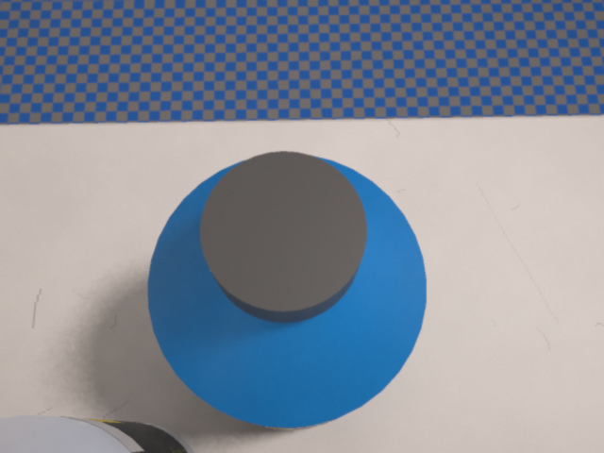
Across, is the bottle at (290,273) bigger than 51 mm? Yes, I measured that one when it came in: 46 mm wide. nope
